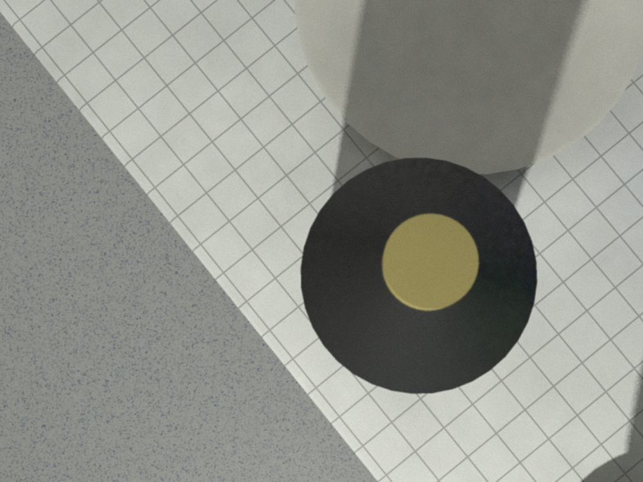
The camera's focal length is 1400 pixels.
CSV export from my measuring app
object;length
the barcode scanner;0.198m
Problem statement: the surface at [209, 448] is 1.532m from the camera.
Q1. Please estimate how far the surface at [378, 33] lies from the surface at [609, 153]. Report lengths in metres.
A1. 0.13

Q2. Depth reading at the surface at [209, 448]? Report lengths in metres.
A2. 1.532

